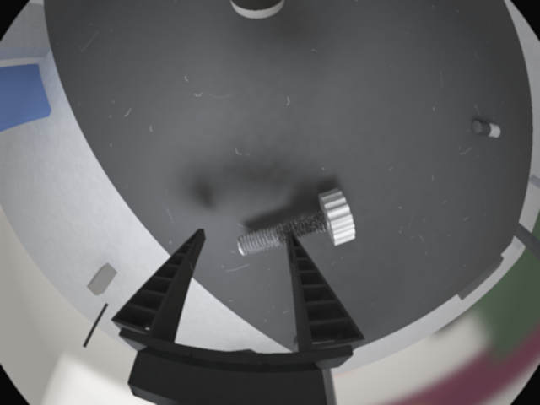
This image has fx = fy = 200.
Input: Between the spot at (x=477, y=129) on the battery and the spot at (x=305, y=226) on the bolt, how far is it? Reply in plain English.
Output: Straight-line distance, the spot at (x=305, y=226) on the bolt to the spot at (x=477, y=129) on the battery: 10 inches.
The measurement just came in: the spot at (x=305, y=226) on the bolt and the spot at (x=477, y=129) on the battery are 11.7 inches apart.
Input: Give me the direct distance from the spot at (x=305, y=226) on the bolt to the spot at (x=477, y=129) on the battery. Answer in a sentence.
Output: The 3D distance between the spot at (x=305, y=226) on the bolt and the spot at (x=477, y=129) on the battery comes to 11.7 inches.
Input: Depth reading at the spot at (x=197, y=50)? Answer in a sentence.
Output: The depth at the spot at (x=197, y=50) is 5.6 inches.
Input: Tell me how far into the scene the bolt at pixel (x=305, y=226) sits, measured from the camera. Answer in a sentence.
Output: The distance from the camera to the bolt at pixel (x=305, y=226) is 7.6 inches.
